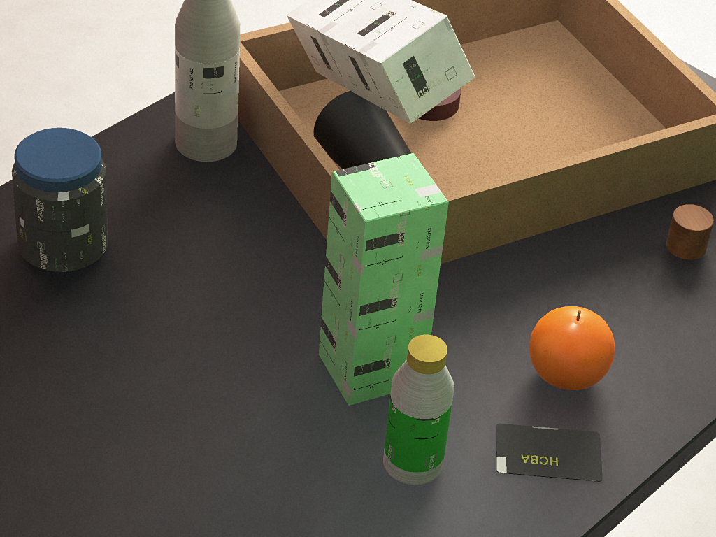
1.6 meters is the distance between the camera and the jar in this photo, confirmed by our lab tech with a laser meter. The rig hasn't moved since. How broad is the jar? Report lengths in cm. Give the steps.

Depth ~ 160.0 cm (from the question)
Edges: (14, 201), (106, 198)
Size in pixels = sqrt((106 - 14)**2 + (201 - 198)**2) = 92 px
Focal length ~ 1800 px
Physical size = depth * size in pixels / focal length = 160.0 * 92 / 1800 = 8.2 cm
